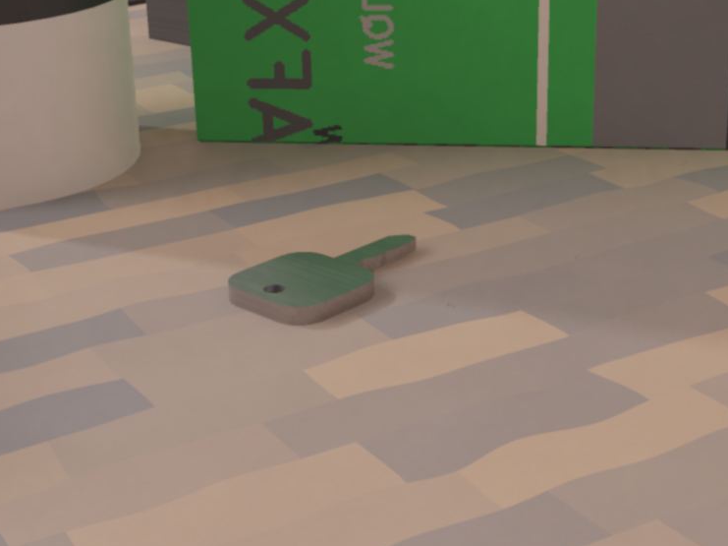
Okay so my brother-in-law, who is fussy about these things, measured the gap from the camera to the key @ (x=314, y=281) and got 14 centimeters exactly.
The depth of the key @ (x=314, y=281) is 14 centimeters.
